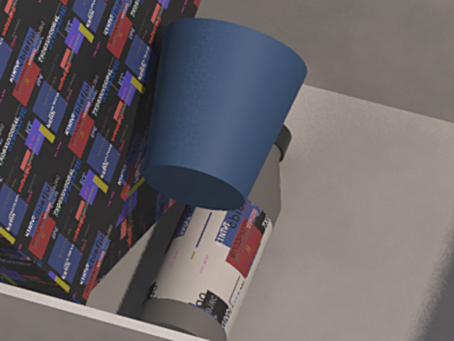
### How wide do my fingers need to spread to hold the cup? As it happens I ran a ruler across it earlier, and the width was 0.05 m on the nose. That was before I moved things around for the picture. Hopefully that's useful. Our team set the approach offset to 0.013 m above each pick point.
0.05 m.

